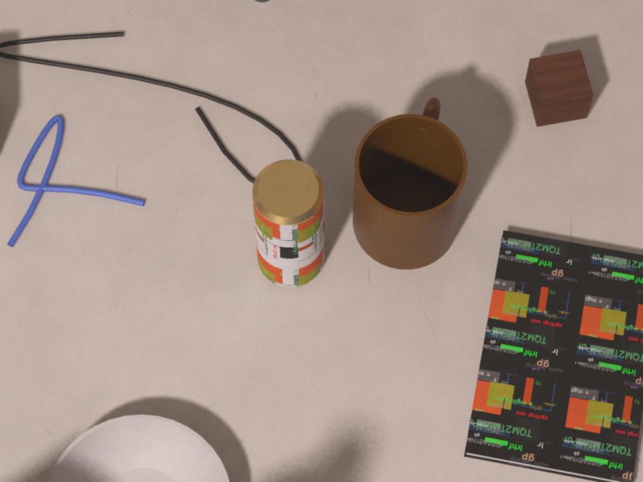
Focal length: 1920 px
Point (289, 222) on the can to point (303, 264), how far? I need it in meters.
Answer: 0.08 m
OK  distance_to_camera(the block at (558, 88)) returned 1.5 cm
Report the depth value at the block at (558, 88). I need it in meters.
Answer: About 1.54 m, going by the photo. Is 1.5 cm a typo?
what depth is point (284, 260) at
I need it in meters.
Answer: 1.46 m
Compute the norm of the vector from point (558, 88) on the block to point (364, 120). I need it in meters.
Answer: 0.16 m
